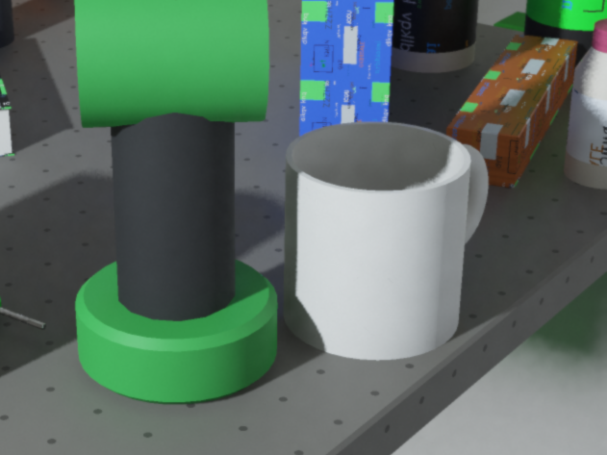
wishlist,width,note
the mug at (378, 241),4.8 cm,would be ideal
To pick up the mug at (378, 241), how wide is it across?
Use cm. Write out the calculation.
Depth ~ 68.3 cm
Opposite edges: (285, 239), (467, 241)
Size in pixels = sqrt((467 - 285)**2 + (241 - 239)**2) = 182 px
Focal length ~ 1410 px
True size = depth * size in pixels / focal length = 68.3 * 182 / 1410 = 8.8 cm
